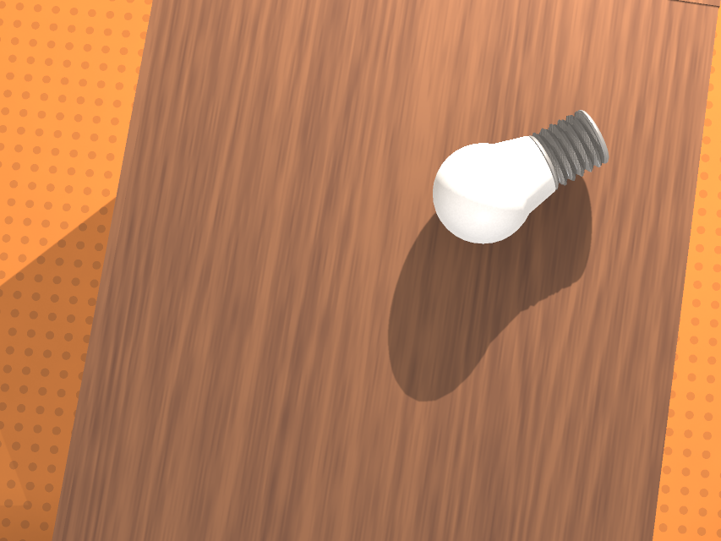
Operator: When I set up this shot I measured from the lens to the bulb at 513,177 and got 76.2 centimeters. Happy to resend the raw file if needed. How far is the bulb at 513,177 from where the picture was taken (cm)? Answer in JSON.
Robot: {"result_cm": 76.2}
